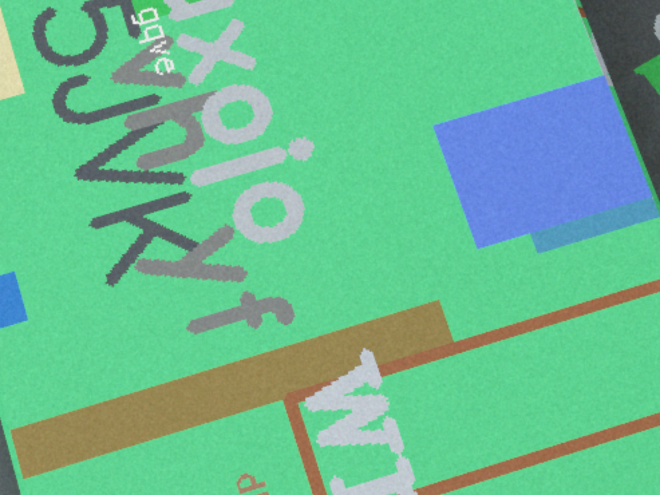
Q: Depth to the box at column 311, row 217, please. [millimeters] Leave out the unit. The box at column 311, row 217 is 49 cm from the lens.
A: 490
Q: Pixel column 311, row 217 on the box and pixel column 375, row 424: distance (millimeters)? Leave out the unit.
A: 42
